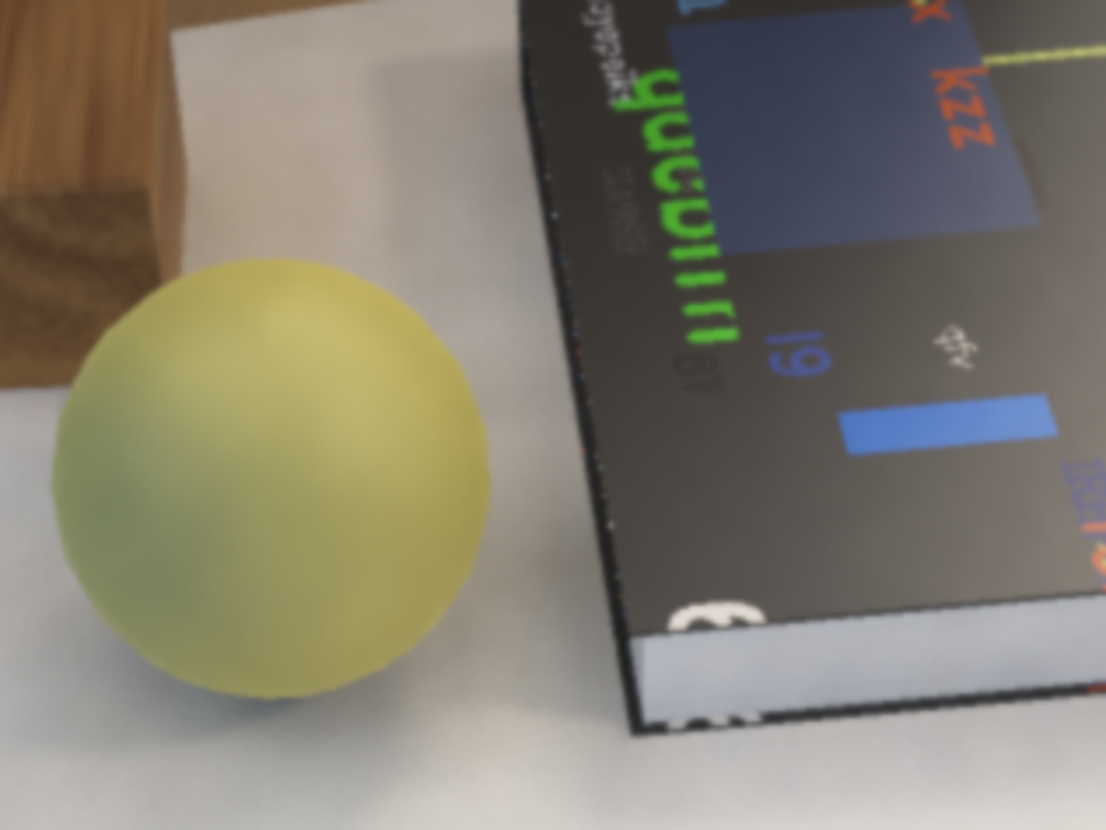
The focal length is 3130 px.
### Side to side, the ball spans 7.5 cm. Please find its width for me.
7.5 cm.

